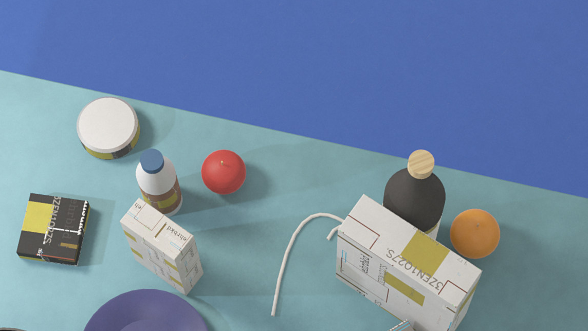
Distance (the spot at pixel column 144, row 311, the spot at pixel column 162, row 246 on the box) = 0.5 feet
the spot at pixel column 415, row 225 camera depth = 5.6 feet
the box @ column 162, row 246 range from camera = 5.6 feet
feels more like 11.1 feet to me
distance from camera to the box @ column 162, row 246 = 5.6 feet
